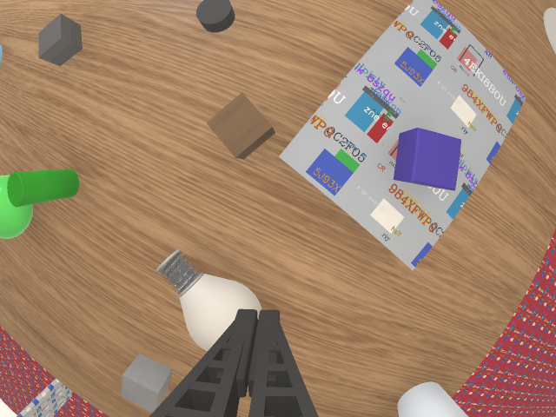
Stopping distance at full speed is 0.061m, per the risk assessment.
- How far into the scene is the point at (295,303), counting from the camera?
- 0.216m
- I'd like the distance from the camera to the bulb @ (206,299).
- 0.17m
